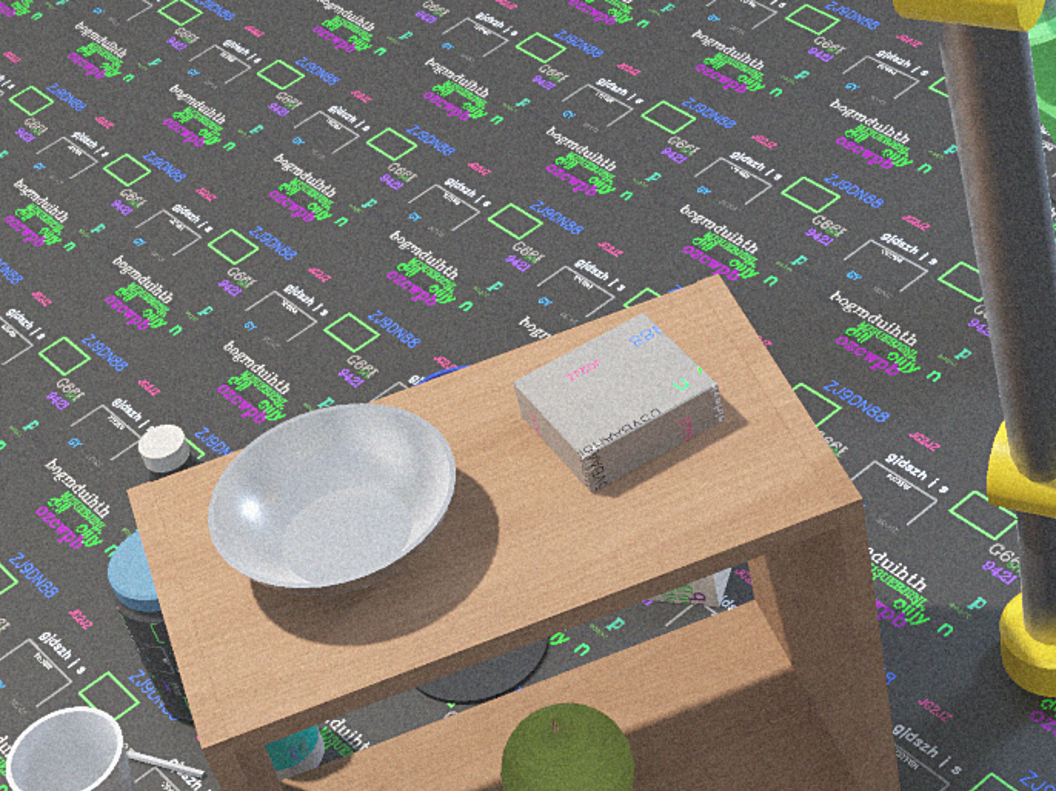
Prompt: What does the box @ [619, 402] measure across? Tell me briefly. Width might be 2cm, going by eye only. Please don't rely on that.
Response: roughly 9cm

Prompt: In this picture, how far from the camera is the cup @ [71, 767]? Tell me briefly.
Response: That's 147cm.

